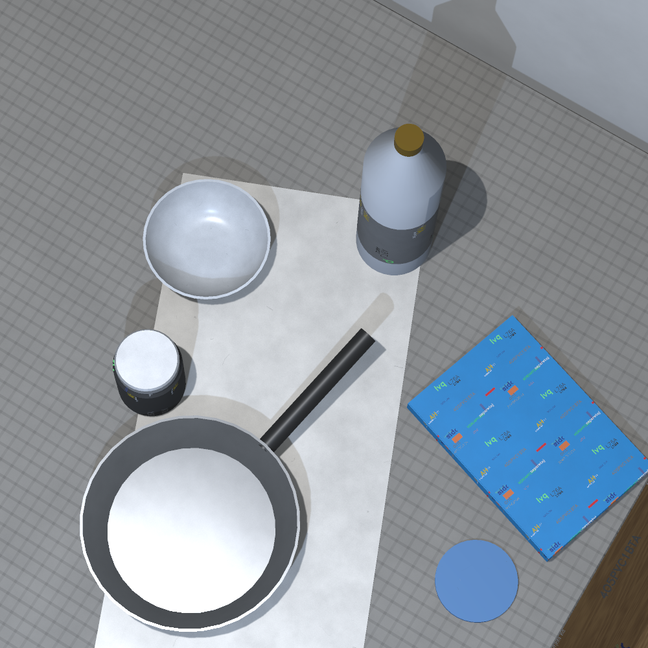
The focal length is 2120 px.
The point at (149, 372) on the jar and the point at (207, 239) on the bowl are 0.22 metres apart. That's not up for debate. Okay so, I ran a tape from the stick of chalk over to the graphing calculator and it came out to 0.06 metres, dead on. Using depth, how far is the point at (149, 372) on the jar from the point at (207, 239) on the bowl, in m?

The stated value is 0.22 metres.

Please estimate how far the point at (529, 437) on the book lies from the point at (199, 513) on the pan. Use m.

0.38 metres

